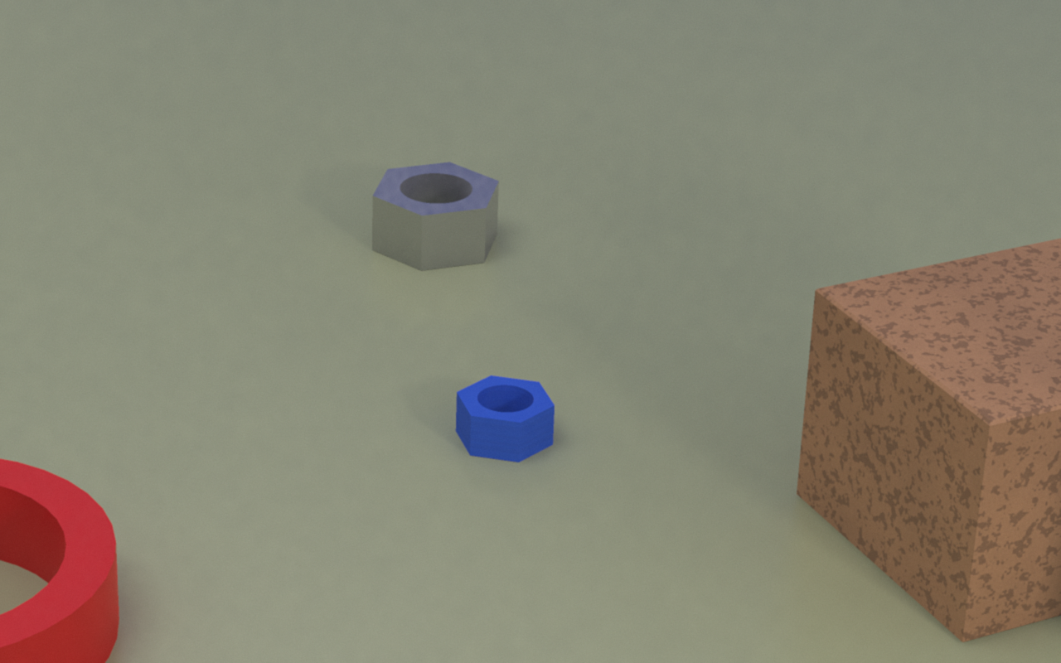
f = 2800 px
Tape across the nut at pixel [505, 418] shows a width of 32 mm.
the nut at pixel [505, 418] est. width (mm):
32
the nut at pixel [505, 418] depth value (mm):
912
